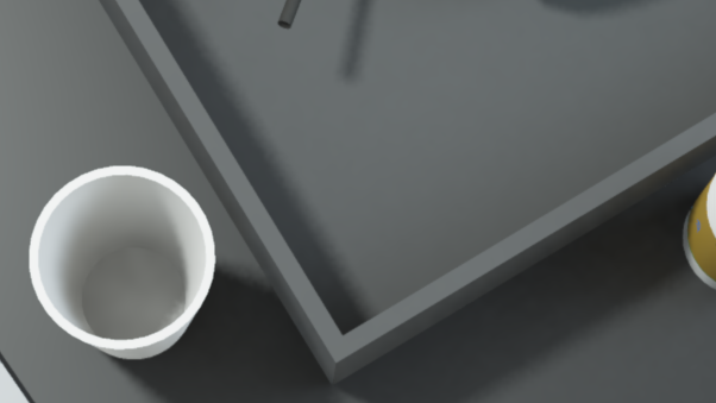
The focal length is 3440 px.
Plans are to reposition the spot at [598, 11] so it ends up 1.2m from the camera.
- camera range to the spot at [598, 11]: 1.38m.
